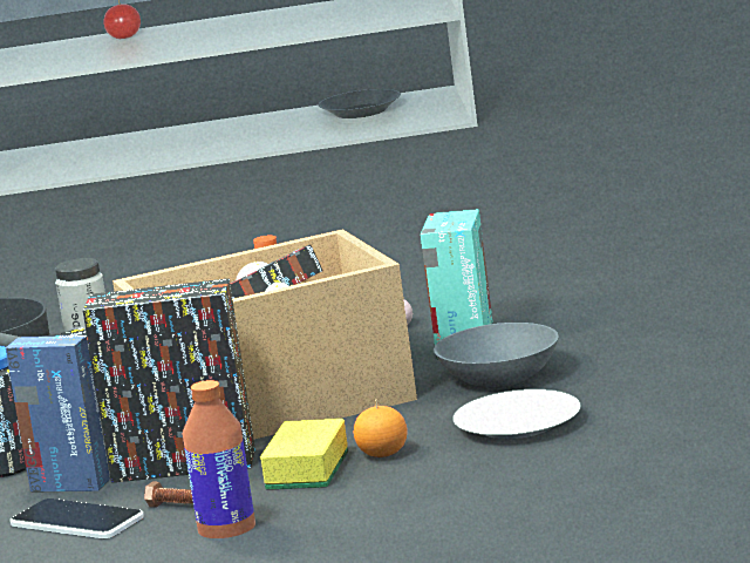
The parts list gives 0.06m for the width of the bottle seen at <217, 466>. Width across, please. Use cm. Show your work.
Real size: about 6.0 cm (as stated)
So the width is 6.0 cm.
